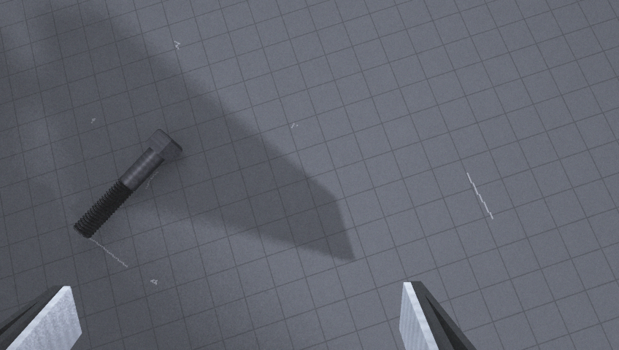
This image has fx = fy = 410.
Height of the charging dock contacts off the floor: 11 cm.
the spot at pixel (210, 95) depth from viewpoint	13.1 cm
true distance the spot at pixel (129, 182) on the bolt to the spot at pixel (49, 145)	3.5 cm
